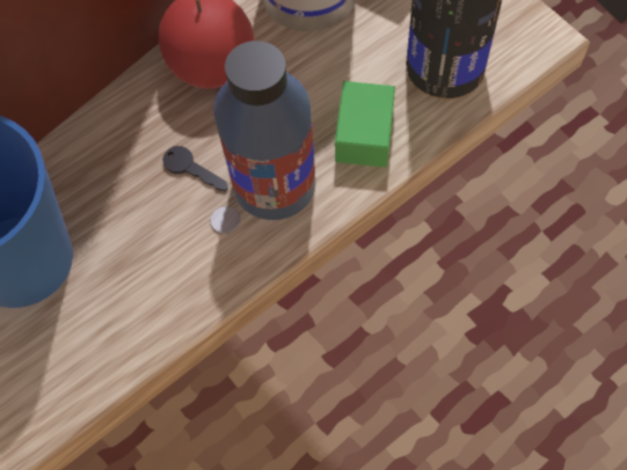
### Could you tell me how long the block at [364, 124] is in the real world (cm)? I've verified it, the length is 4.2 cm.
4.2 cm

